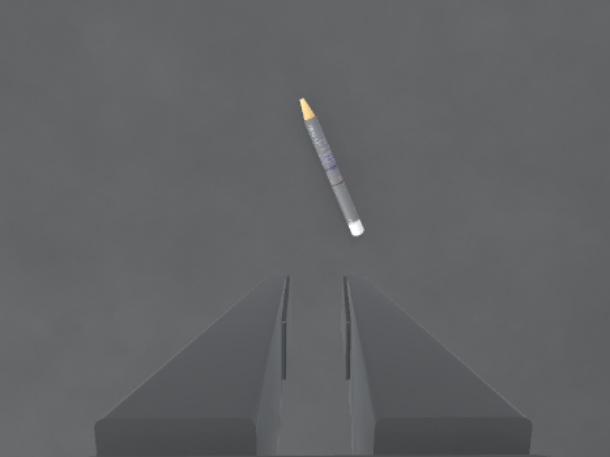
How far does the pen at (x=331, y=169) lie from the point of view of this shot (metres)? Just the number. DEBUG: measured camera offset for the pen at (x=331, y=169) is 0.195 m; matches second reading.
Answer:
0.195
